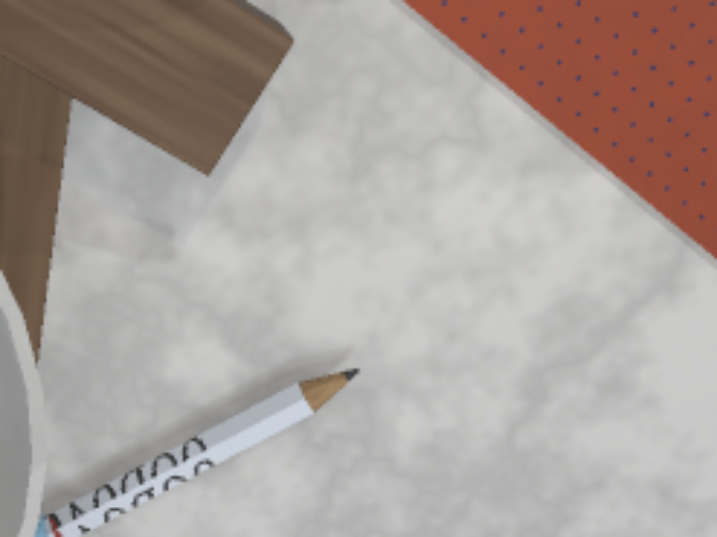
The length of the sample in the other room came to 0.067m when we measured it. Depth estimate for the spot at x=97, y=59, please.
0.169m
